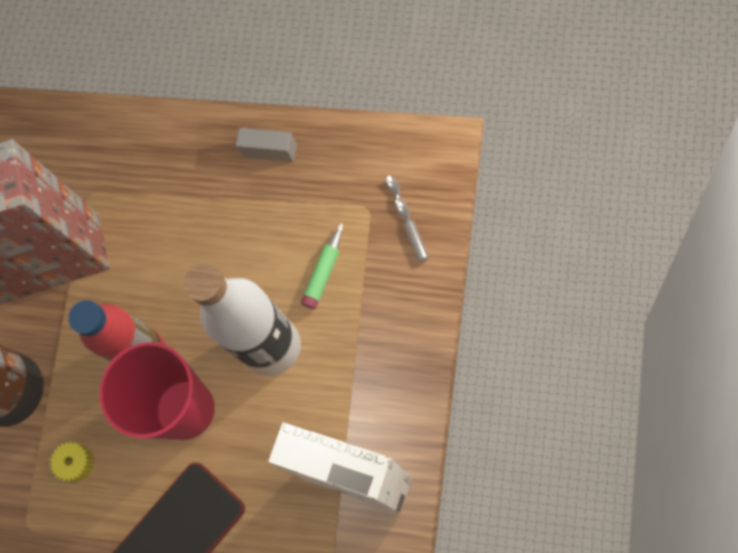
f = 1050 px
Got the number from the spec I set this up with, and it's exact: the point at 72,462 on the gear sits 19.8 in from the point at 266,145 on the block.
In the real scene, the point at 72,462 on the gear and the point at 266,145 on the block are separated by 19.8 in, point to point.
